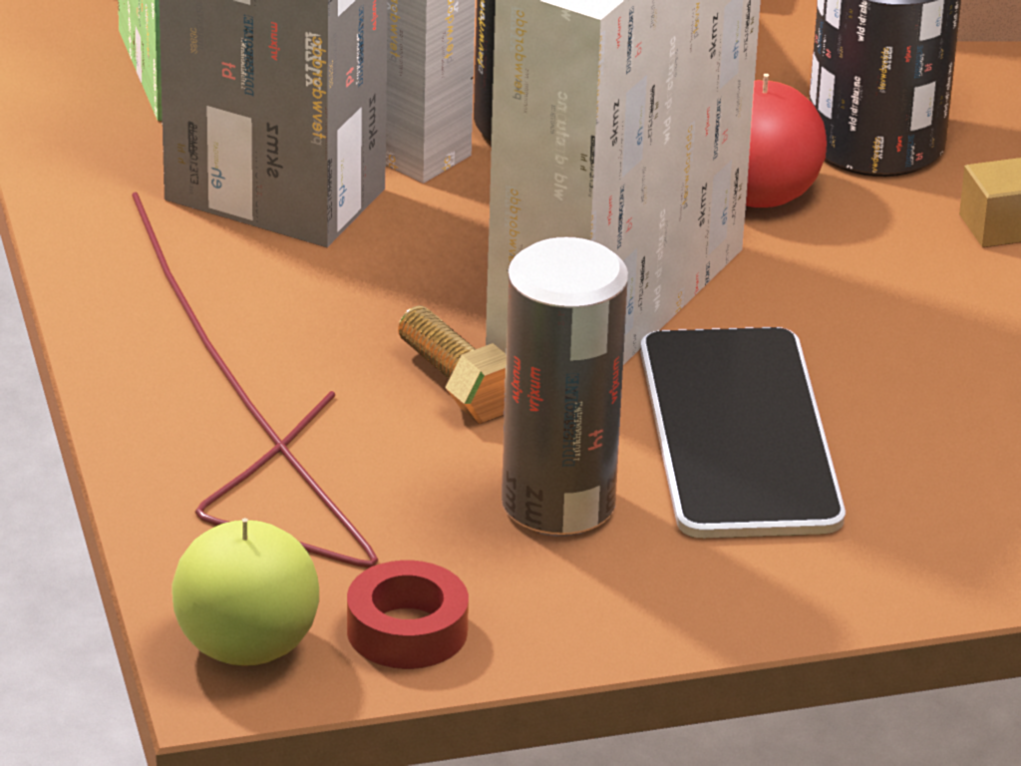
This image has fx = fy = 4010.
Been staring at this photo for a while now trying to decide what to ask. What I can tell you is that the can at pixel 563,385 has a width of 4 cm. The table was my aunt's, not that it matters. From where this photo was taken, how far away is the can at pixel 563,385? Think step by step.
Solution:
Physical size ≈ 4.0 cm (your figure)
Endpoints: (506, 384), (621, 389)
Apparent size = √((621 − 506)² + (389 − 384)²) = 115 px
Depth = focal length × physical size / apparent size = 4010 × 4.0 / 115 = 139.5 cm
